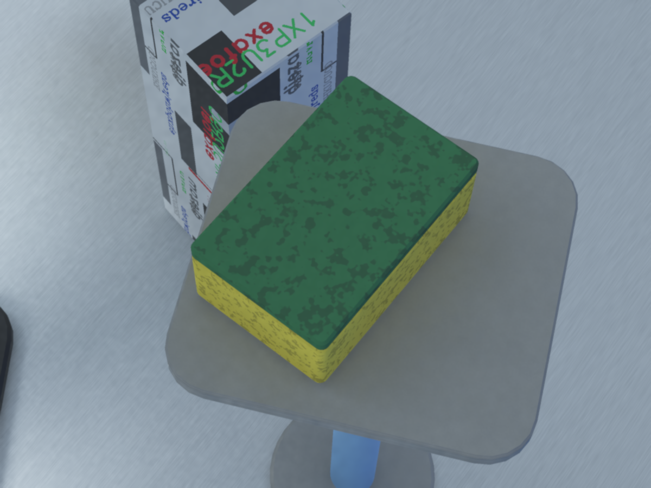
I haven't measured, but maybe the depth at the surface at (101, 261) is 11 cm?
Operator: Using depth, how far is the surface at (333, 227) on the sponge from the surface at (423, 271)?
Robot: about 5.2 cm
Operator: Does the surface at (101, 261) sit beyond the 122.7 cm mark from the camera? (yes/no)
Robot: no
